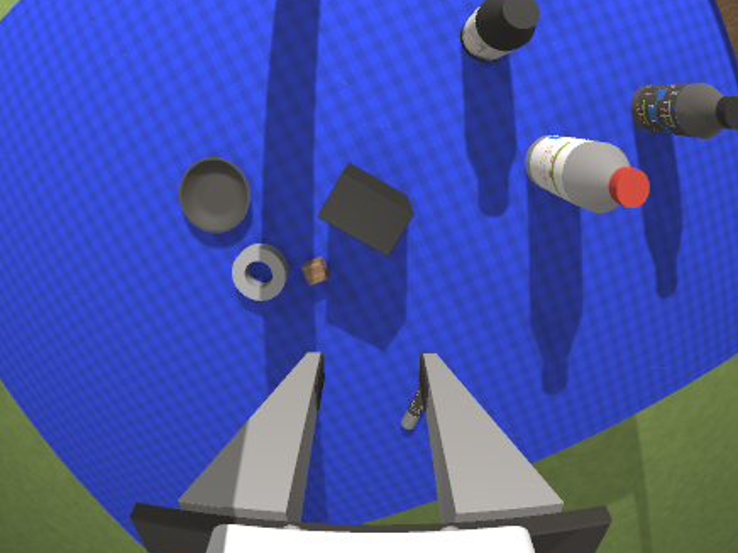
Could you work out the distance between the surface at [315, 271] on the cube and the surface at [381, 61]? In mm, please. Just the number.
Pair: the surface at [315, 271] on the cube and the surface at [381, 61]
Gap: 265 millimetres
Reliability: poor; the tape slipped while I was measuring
232
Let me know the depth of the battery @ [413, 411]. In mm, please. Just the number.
553
